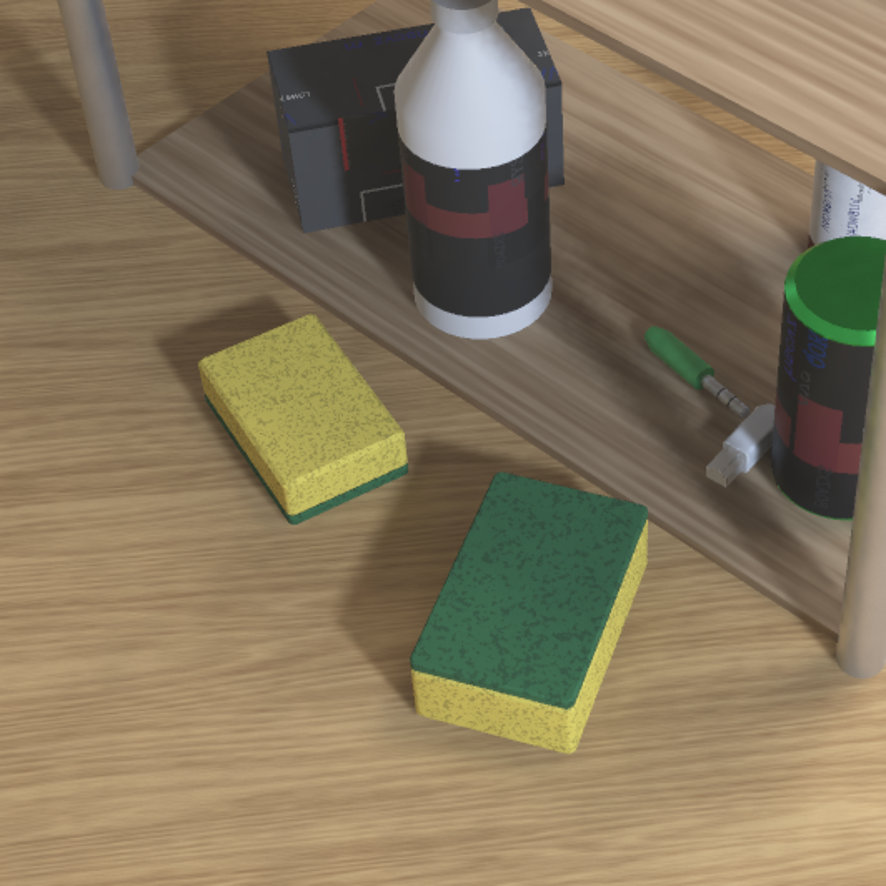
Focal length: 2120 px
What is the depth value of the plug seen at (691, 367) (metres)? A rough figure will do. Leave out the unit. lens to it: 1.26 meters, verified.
1.26

